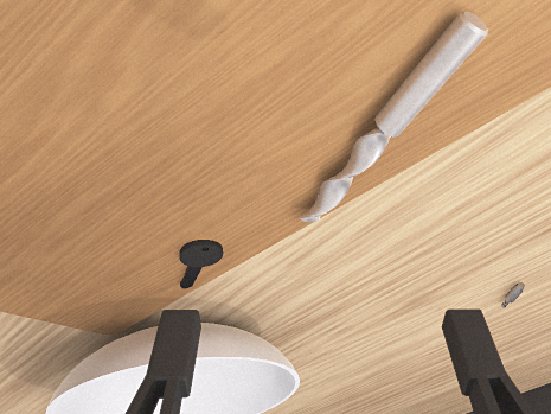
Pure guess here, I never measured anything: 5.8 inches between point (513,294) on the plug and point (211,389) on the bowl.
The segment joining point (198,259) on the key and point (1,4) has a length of 6.1 inches.
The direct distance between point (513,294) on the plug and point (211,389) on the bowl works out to 9.6 inches.
